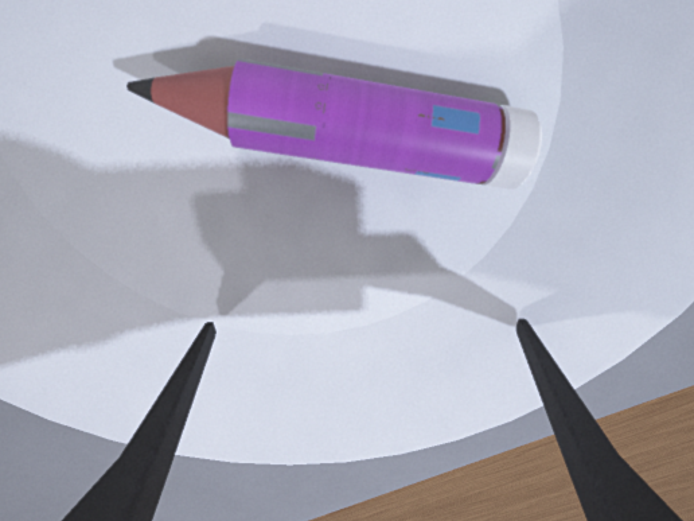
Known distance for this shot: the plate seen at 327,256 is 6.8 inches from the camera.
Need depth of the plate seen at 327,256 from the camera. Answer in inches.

6.8 inches

